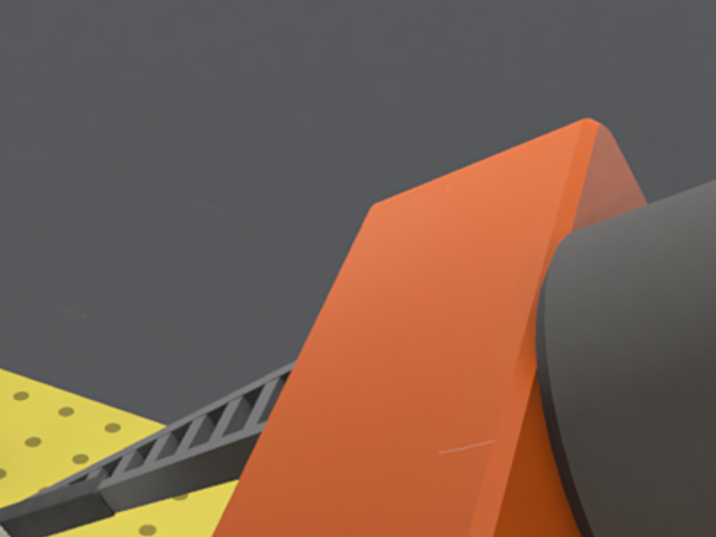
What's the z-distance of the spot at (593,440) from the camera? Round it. 18 cm.
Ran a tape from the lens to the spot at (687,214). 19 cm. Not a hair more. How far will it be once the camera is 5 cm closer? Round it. 14 cm.
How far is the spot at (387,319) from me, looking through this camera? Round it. 22 cm.
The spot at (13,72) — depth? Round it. 254 cm.
